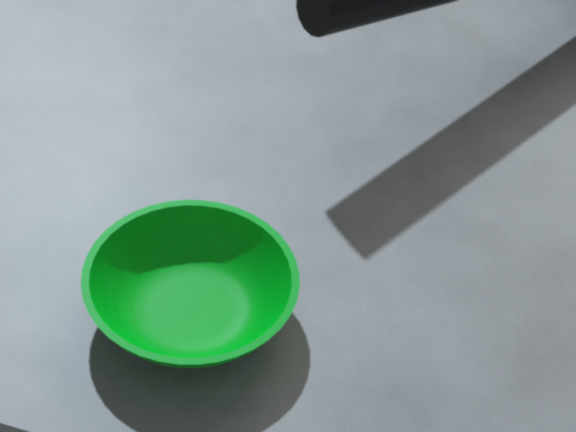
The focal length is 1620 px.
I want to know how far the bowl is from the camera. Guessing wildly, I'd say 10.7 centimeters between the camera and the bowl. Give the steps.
True size ≈ 8.1 cm
Endpoints: (80, 283), (299, 283)
Size in pixels = 299 - 80 = 219 px
Distance = focal length · true size / size in pixels = 1620 · 8.1 / 219 = 59.9 cm
